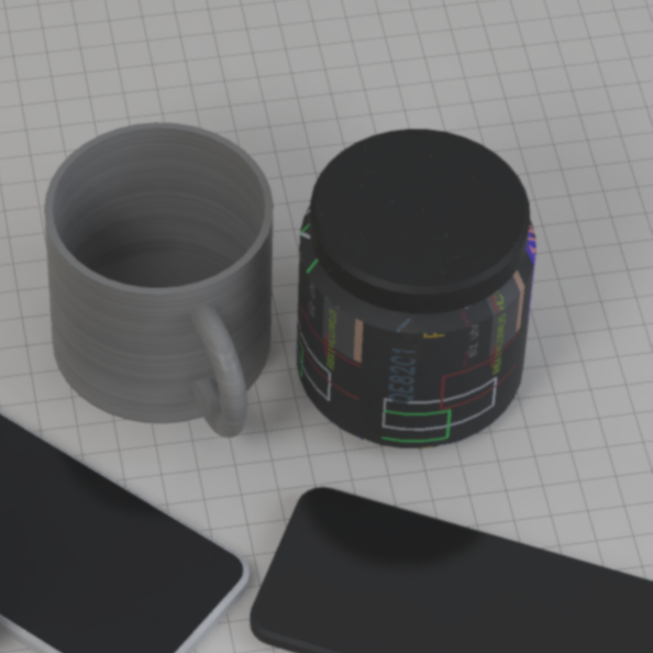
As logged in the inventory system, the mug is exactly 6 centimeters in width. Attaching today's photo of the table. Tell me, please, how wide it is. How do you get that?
Actual size = 6.0 cm (given)
There's nothing to calculate: the width is 6.0 cm.
